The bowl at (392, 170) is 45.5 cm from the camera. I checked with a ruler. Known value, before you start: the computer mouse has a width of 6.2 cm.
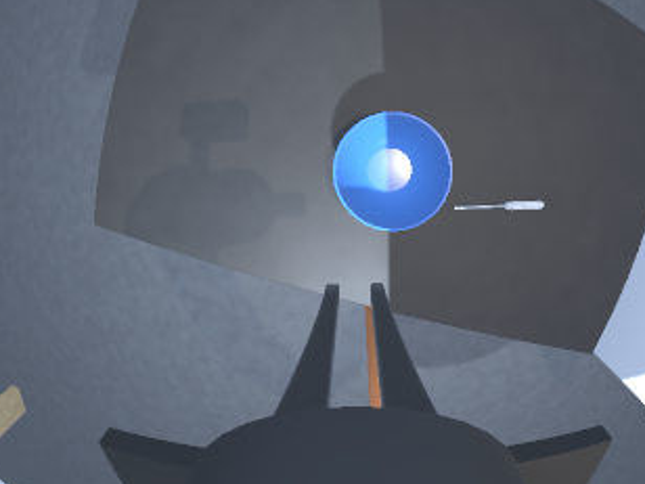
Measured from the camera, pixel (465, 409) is 144.2 cm away.
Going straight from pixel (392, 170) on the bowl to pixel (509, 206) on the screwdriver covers 17.3 cm.
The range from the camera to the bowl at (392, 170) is 45.5 cm.
